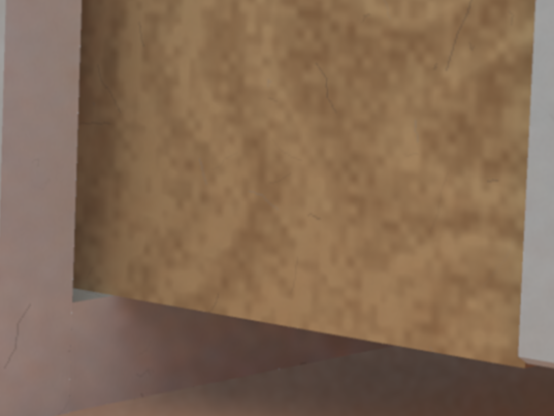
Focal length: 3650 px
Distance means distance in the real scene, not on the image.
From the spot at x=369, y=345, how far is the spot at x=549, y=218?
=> about 11.8 centimeters
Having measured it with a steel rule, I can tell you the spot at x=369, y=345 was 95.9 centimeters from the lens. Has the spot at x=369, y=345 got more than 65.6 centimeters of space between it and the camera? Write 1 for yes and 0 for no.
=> 1
